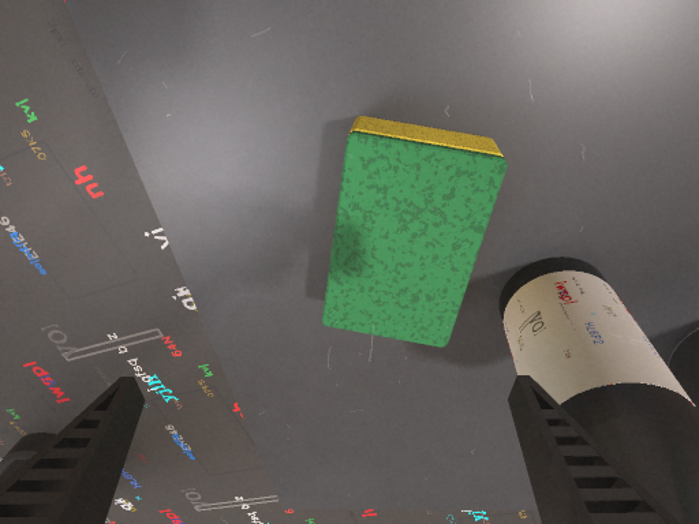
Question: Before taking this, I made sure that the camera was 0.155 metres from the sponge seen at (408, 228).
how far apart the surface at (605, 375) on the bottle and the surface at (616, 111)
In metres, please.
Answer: around 0.09 metres

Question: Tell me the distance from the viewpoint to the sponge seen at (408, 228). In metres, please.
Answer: 0.155 metres

